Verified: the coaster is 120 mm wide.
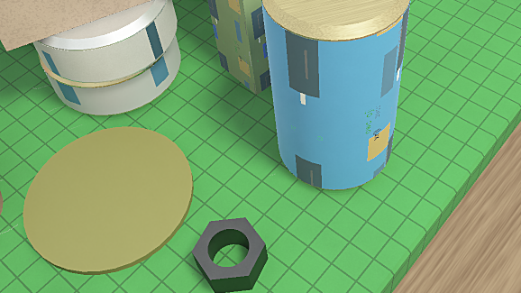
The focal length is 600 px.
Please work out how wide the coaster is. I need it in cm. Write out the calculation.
Actual size ~ 12.0 cm (from the question)
Answer: 12.0 cm
